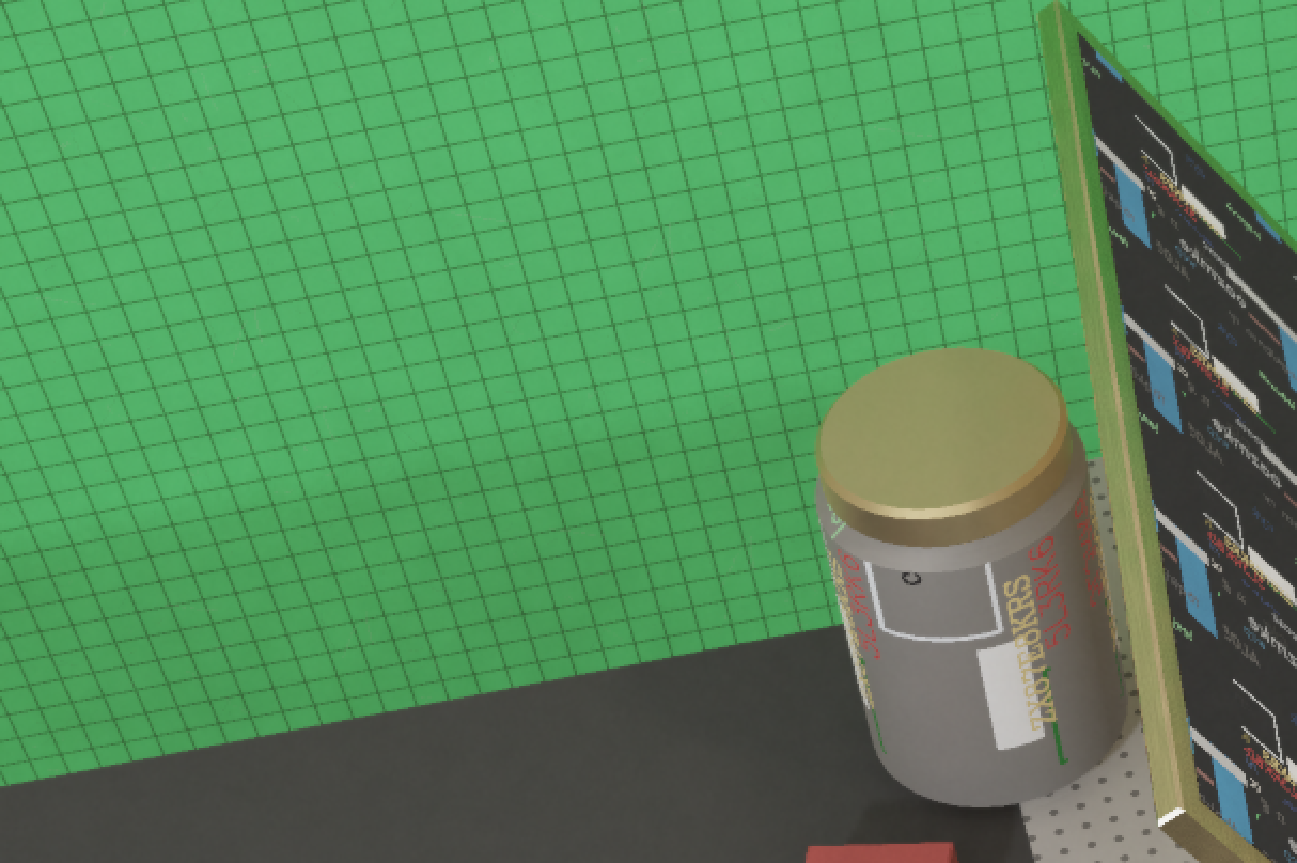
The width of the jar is 79mm.
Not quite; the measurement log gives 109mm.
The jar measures 109mm across.
